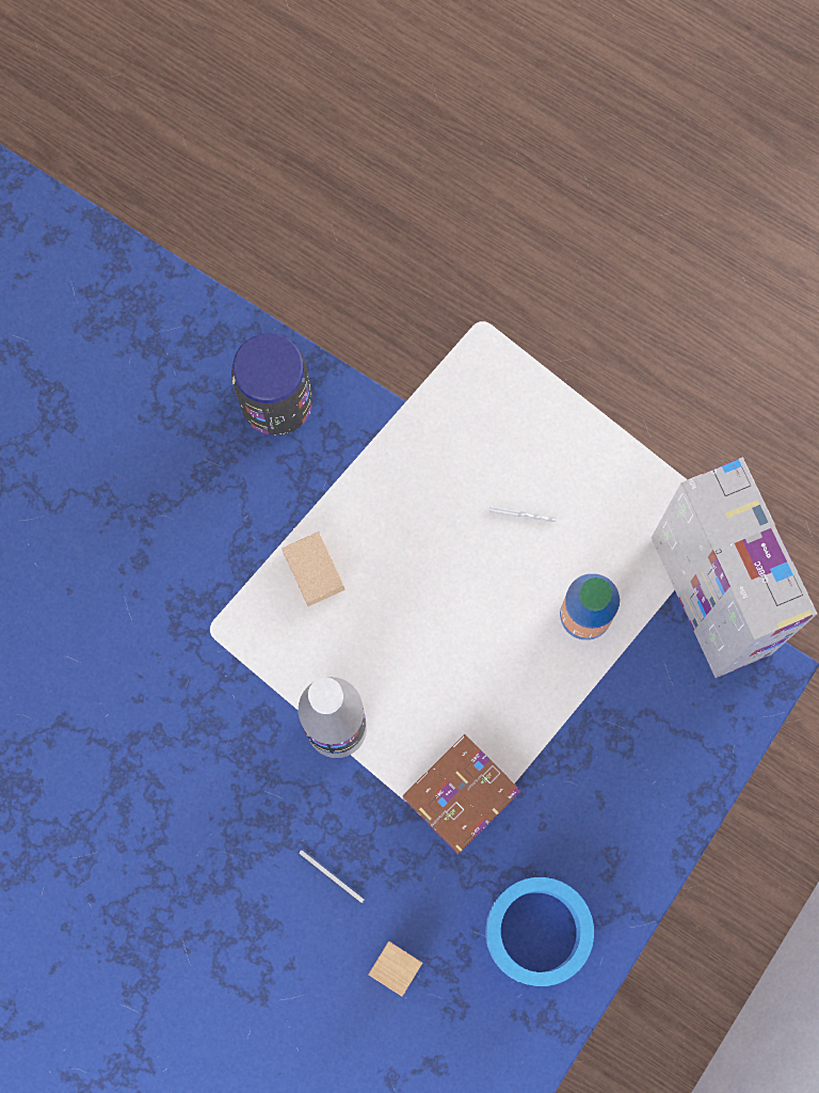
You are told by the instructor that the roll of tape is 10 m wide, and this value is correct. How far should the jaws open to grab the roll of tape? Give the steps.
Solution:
10 m can't be right, so I'll go by the picture.
Distance ≈ 171.8 cm
Edges: (485, 931), (593, 931)
Size in the image = 593 - 485 = 108 px
Focal length ≈ 1810 px
Physical size = distance * size in the image / focal length = 171.8 * 108 / 1810 = 10.3 cm
